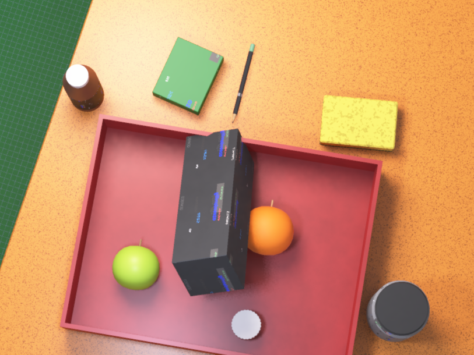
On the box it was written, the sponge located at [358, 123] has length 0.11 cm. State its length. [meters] That 0.11 cm doesn't fit this picture. I'd estimate 0.11 metres.
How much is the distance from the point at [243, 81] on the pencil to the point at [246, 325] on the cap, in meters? 0.35 metres
